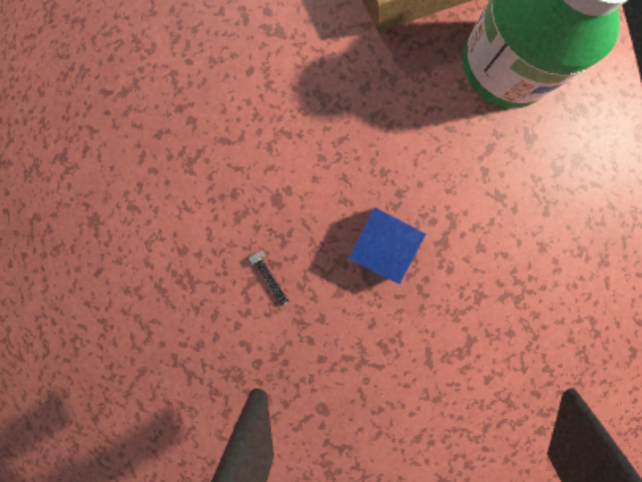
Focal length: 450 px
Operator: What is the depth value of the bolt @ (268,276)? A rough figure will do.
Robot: That's 0.25 m.
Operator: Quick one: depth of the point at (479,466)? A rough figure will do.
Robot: That's 0.25 m.
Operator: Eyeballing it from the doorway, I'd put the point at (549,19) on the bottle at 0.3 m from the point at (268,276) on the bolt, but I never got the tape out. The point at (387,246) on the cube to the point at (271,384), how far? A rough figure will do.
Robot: 0.12 m
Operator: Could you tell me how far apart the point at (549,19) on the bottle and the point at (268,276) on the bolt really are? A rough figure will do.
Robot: 0.19 m
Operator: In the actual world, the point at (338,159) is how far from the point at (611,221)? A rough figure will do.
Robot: Close to 0.17 m.
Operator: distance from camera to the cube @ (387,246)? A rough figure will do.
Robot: Maybe 0.22 m.
